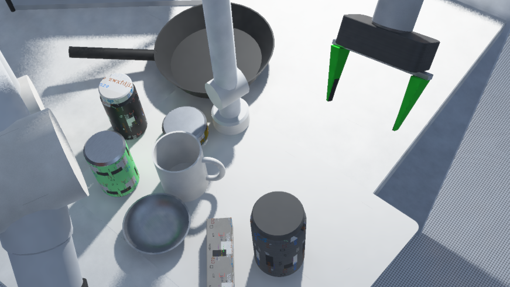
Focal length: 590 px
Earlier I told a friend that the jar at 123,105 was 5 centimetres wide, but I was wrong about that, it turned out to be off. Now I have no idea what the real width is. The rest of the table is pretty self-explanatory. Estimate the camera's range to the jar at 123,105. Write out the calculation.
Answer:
Real span ≈ 6.3 cm
Endpoints: (106, 112), (139, 100)
Span in the image = √((139 − 106)² + (112 − 100)²) = 35 px
Depth = focal length × real span / span in the image = 590 × 6.3 / 35 = 106.2 cm
